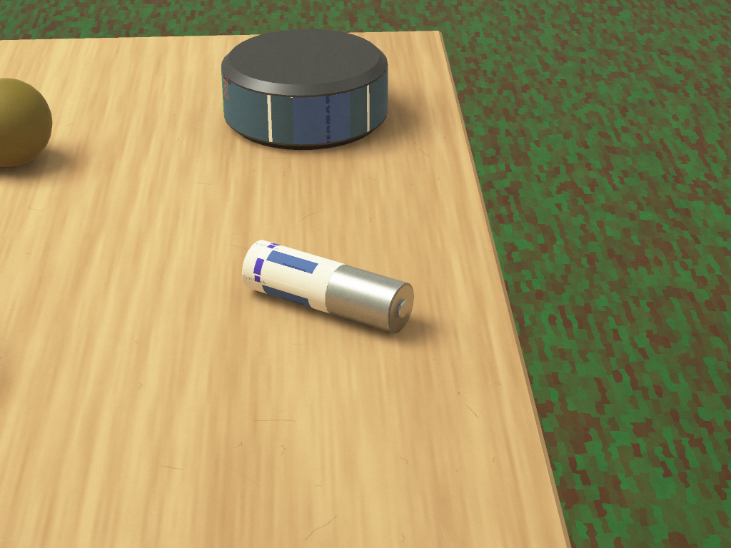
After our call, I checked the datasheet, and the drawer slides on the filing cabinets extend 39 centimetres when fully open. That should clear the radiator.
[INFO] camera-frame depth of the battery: 59 centimetres
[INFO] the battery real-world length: 7 centimetres
